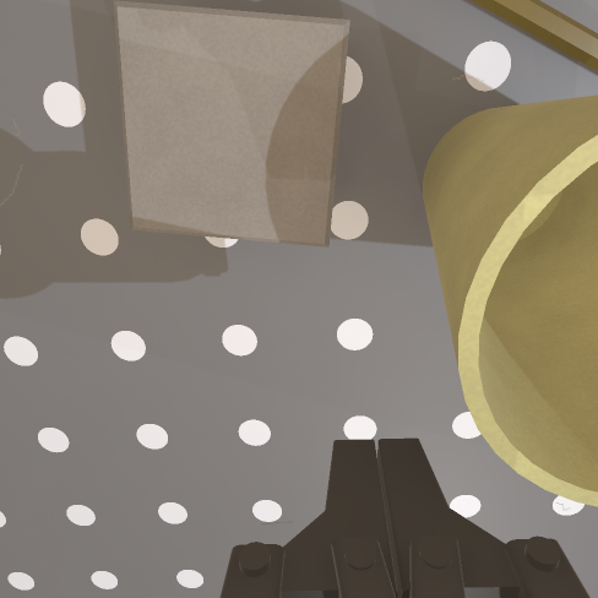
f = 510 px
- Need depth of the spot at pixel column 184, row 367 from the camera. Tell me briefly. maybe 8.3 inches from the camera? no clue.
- I'd say 8.2 inches.
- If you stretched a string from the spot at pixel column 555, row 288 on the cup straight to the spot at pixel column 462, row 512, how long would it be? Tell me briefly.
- About 5.2 inches, straight-line.
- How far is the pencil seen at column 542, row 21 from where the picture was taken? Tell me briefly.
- That's 5.6 inches.
